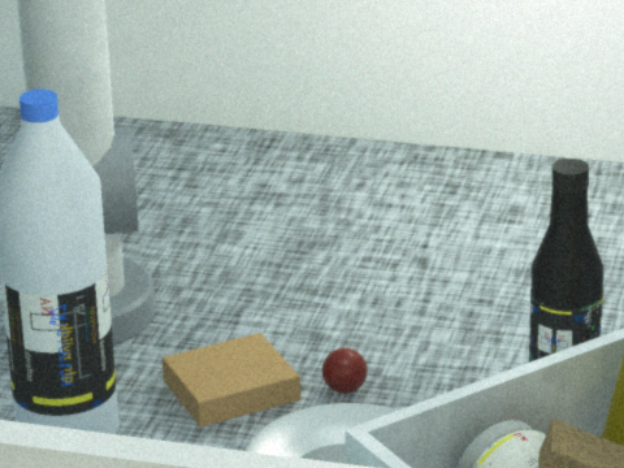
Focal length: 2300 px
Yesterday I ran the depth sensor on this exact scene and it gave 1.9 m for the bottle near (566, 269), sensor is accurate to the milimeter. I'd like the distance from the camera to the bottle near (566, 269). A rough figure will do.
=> 1.9 m
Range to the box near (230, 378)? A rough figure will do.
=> 2 m
